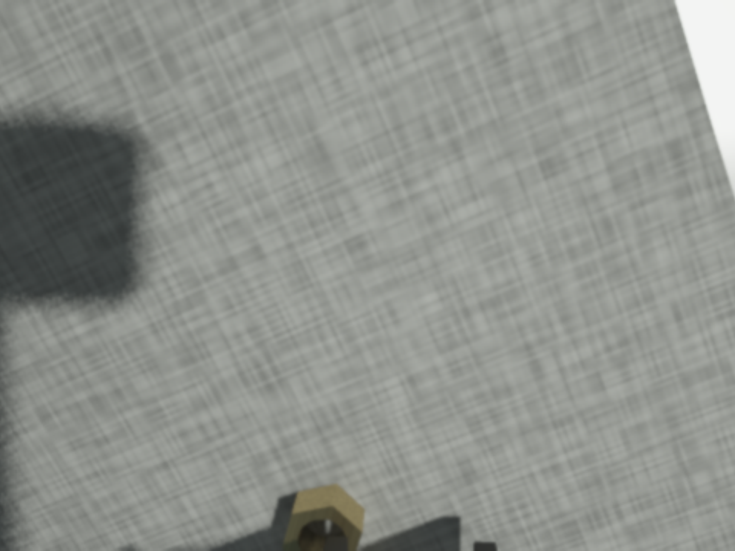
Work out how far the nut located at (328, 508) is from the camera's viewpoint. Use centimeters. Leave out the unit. 15.8
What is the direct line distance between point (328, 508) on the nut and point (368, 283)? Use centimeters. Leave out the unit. 6
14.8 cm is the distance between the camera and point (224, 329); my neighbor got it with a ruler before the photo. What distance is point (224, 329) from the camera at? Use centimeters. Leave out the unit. 14.8
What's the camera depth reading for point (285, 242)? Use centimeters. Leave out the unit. 14.2
